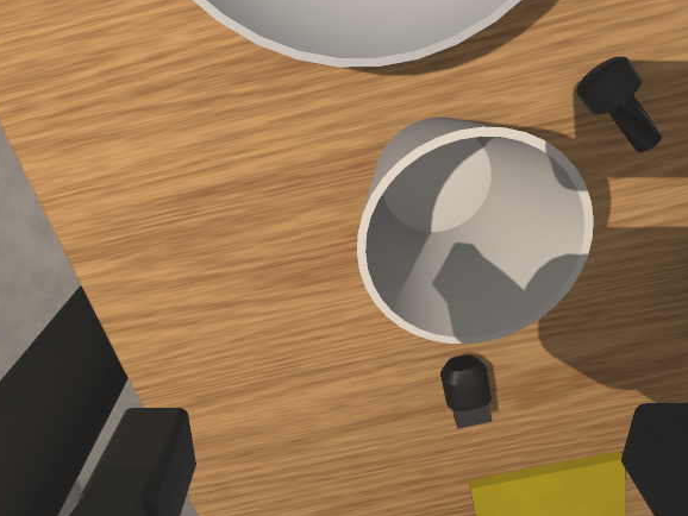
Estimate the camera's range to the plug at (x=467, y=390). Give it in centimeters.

roughly 29 cm

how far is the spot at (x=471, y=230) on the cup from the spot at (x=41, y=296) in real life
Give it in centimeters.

roughly 107.6 cm

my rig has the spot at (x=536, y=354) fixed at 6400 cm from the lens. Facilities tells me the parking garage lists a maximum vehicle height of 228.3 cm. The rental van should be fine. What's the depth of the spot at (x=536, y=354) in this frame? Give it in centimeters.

Roughly 30.5 cm. The 6400 cm figure must have the wrong number or unit.

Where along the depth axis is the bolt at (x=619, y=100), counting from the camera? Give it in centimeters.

roughly 22.3 cm

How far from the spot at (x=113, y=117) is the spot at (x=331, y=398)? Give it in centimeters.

roughly 18.5 cm

